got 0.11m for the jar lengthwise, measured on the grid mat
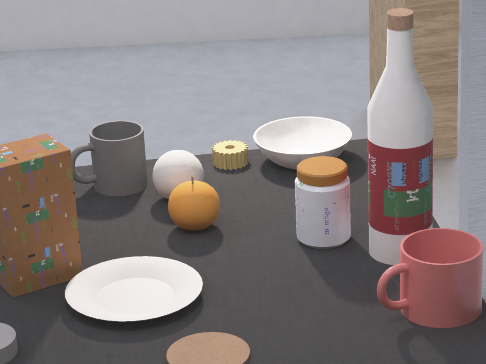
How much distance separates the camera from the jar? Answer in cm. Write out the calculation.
Actual size = 11.0 cm (given)
Edges: (321, 156), (324, 248)
Apparent size = sqrt((324 - 321)^2 + (248 - 156)^2) = 92 px
Focal length: about 1550 px
Depth = focal length * actual size / apparent size = 1550 * 11.0 / 92 = 185.3 cm
